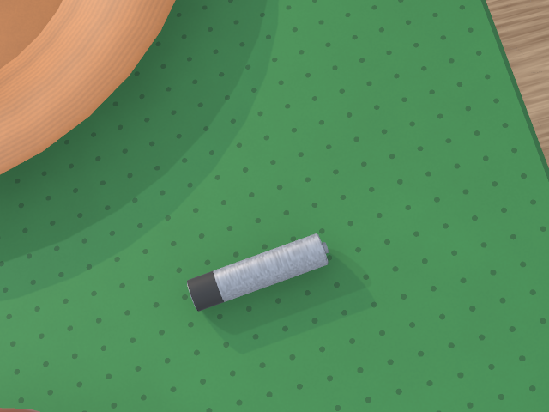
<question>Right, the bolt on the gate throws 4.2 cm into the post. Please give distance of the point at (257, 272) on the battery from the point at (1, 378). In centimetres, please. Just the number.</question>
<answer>8.9</answer>
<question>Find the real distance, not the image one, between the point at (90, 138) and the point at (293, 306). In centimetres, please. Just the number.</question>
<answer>9.5</answer>
